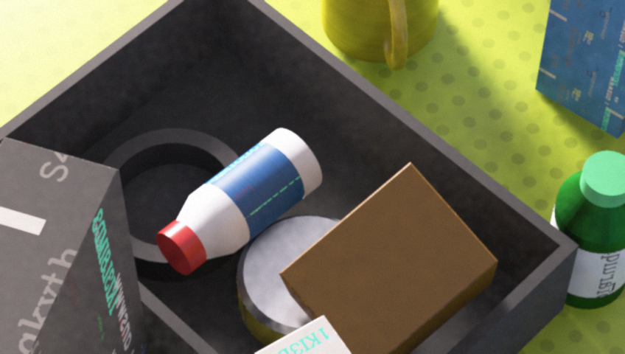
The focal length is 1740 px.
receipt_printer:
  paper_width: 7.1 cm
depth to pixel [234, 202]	101.9 cm
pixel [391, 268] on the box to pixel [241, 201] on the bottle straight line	13 cm
